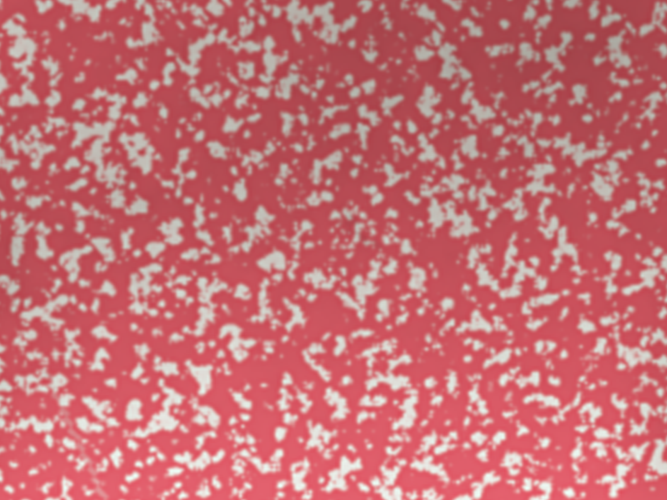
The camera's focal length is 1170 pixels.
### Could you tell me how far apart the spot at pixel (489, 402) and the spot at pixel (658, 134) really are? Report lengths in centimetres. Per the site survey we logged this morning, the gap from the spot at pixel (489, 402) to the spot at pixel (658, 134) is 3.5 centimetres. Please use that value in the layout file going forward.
3.5 centimetres.

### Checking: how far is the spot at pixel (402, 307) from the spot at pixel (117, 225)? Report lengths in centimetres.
Approx. 3.4 centimetres.

